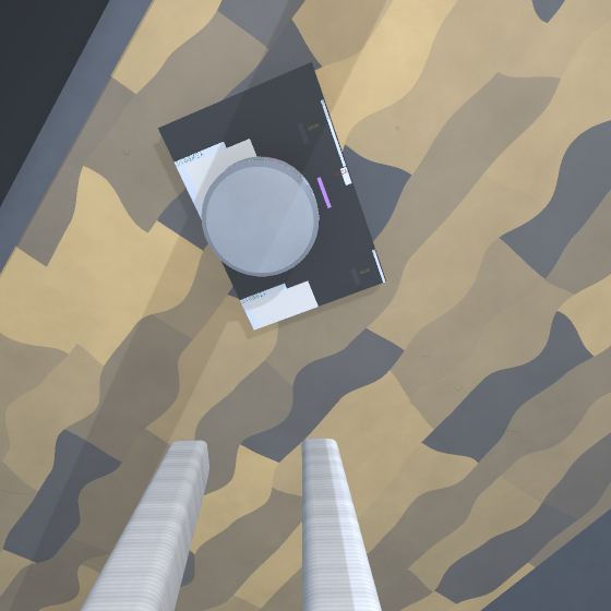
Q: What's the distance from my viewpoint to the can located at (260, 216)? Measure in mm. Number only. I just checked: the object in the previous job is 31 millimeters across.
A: 340
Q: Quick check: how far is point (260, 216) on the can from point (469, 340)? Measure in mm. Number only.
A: 227
